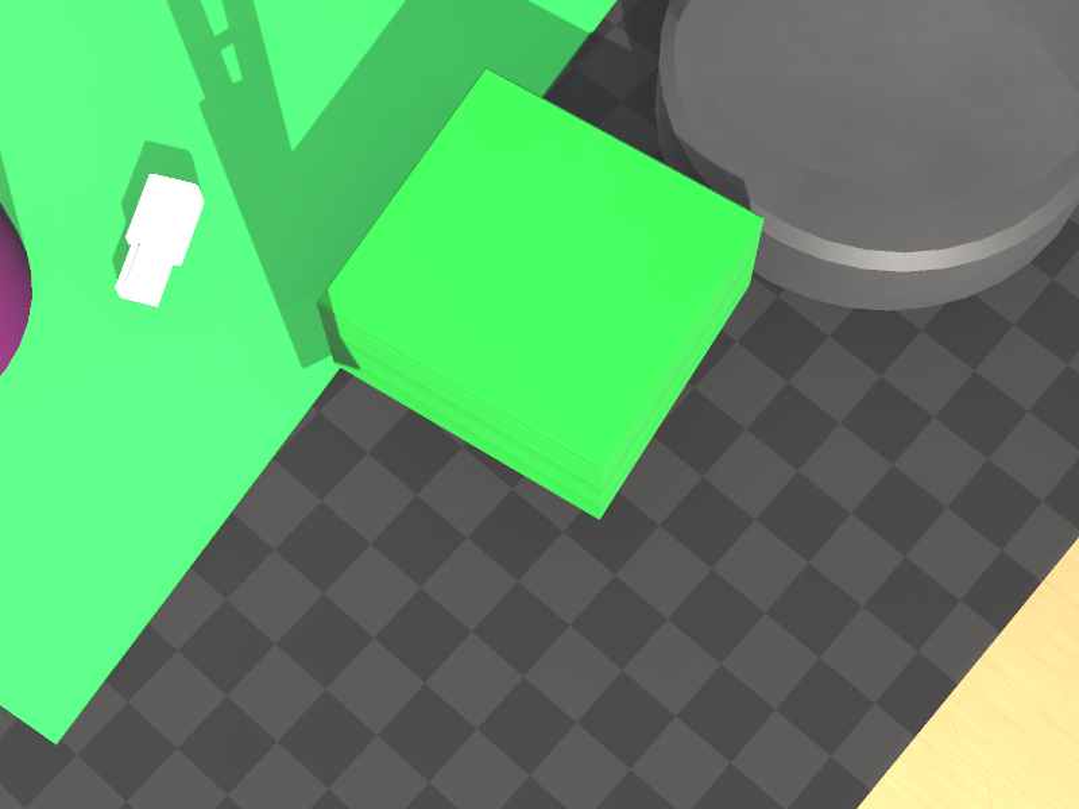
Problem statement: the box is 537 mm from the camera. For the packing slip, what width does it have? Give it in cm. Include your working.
Depth ≈ 53.7 cm (from the question)
Edge pixels: (391, 198), (691, 374)
Size in the image = √((691 - 391)² + (374 - 198)²) = 348 px
Focal length ≈ 1950 px
Physical size = depth · size in the image / focal length = 53.7 · 348 / 1950 = 9.6 cm
